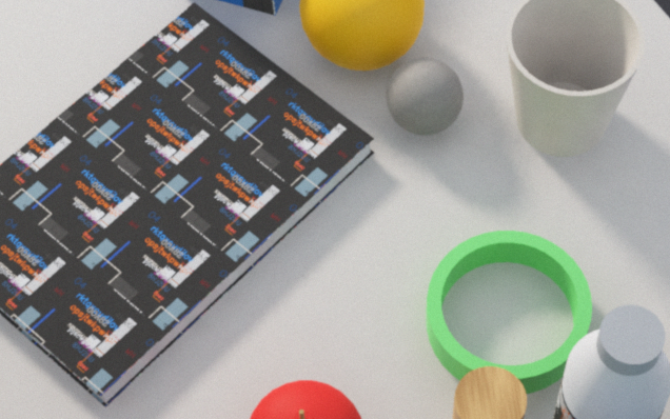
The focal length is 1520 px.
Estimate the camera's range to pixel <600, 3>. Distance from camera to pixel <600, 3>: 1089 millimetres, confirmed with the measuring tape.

1089 millimetres.

